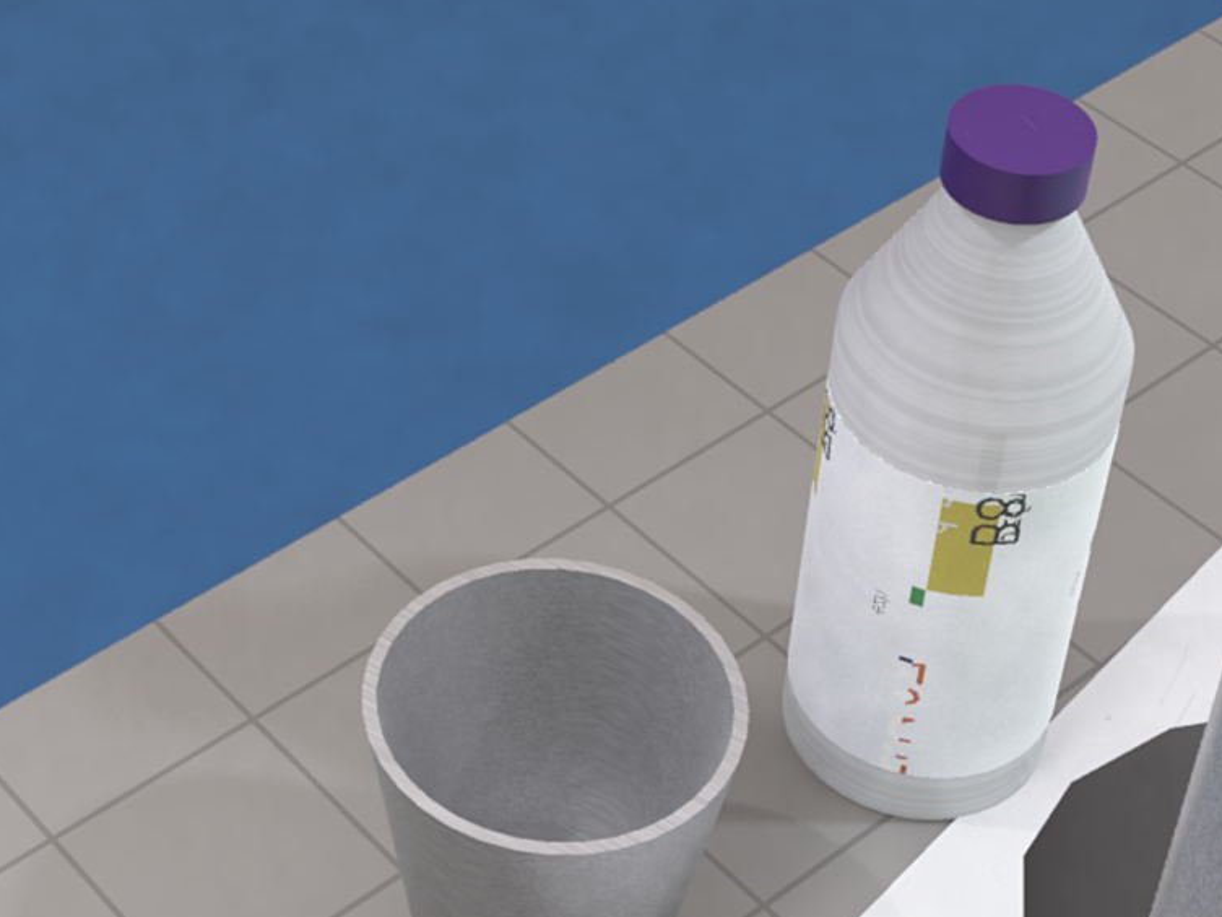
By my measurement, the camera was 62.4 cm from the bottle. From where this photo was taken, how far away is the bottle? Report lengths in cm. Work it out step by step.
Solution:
Distance ≈ 62.4 cm (given)
Answer: 62.4 cm
